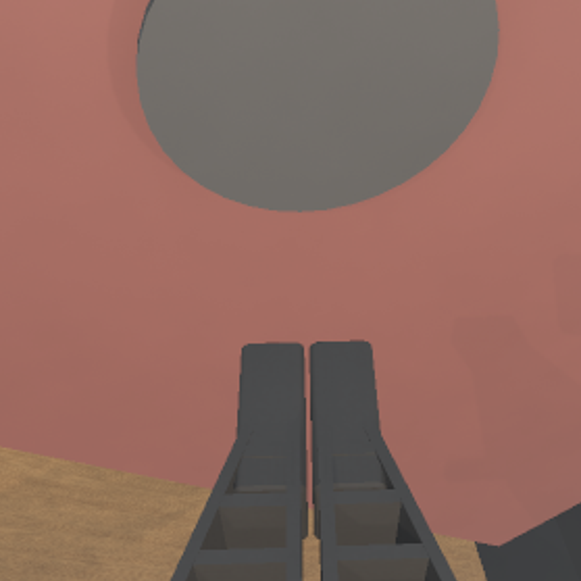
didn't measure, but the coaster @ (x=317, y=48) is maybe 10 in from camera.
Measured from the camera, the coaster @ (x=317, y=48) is 8 in away.
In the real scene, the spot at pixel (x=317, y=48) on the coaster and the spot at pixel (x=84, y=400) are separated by 7 in, point to point.
